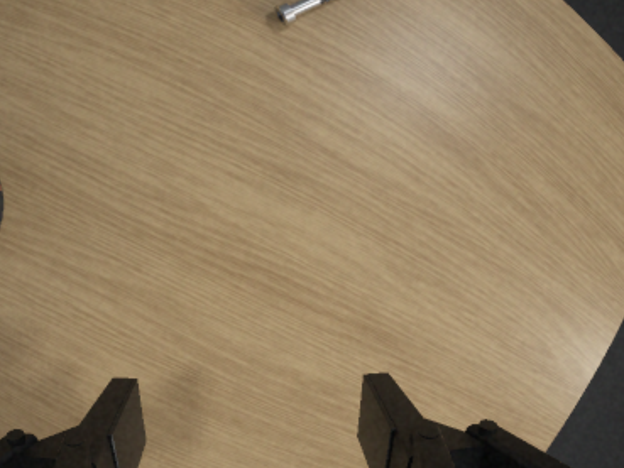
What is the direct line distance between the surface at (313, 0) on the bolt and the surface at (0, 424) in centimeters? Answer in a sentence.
The direct distance between the surface at (313, 0) on the bolt and the surface at (0, 424) works out to 30 cm.
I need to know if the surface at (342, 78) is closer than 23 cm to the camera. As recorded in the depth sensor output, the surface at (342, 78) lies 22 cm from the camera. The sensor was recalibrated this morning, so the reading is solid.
Yes
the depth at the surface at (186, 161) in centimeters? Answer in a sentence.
The surface at (186, 161) has a depth from the camera of 21 cm.
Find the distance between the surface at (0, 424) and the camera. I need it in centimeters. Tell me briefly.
The depth of the surface at (0, 424) is 20 cm.
